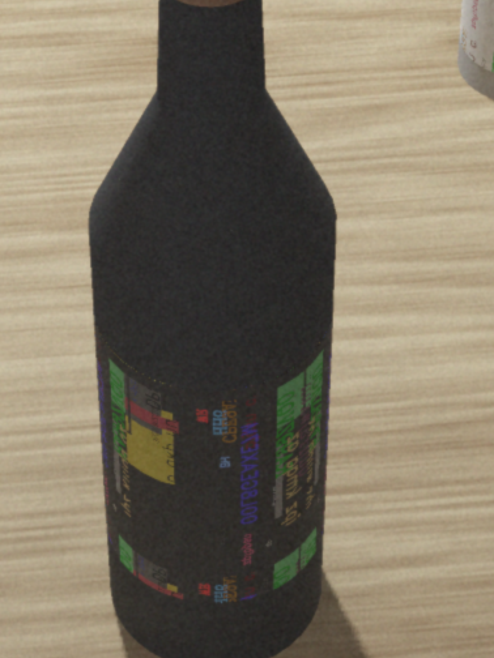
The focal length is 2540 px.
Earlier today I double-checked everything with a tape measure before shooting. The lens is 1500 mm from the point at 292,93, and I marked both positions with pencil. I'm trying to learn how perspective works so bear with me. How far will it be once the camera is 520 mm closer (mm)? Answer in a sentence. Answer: Going by the figure you gave, it's 980 mm.
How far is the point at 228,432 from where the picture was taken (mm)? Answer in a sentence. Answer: The range from the camera to the point at 228,432 is 1093 mm.
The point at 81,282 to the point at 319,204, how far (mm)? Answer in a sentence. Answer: As the crow flies, the point at 81,282 to the point at 319,204 is 366 mm.
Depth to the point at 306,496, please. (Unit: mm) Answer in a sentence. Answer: The point at 306,496 has a depth from the camera of 1159 mm.
